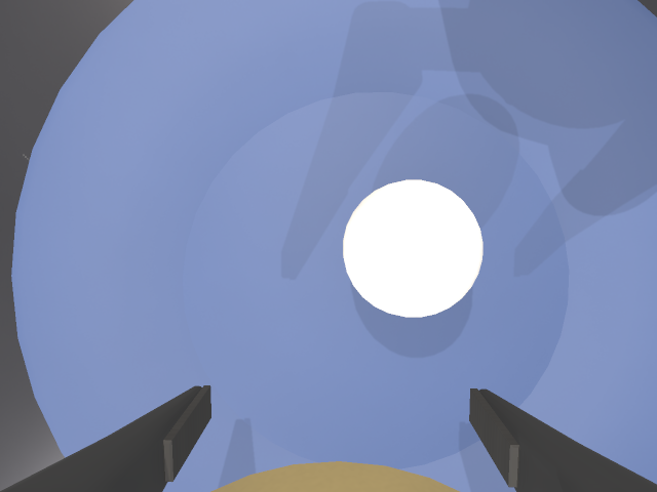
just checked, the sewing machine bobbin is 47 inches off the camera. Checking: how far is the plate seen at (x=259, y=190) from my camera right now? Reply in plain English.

I'd say 7 inches.

